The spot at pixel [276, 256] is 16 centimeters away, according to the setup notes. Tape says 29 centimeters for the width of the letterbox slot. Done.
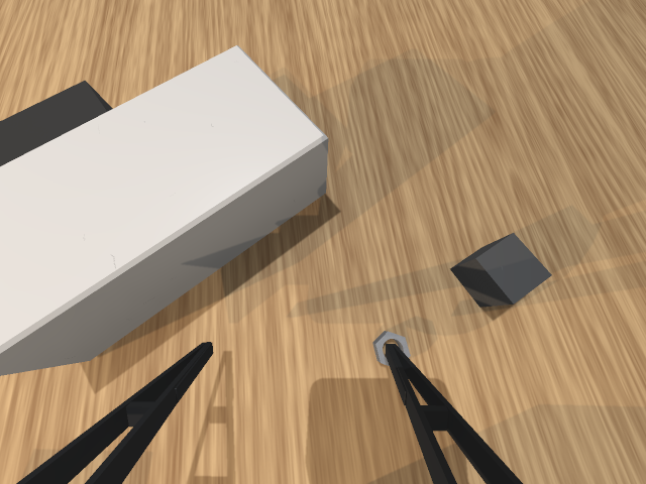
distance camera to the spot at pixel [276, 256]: 16 centimeters.
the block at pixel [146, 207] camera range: 11 centimeters.
